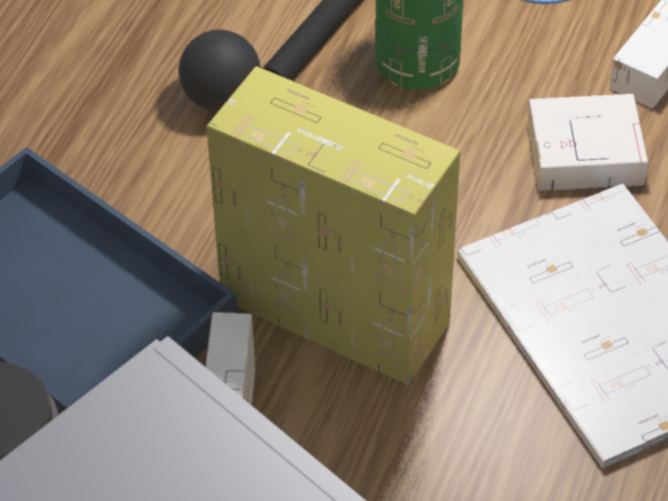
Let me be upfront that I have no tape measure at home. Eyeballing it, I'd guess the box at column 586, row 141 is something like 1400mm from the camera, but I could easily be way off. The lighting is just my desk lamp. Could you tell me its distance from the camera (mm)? Roughly 1612mm
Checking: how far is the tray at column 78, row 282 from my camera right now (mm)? Roughly 1561mm
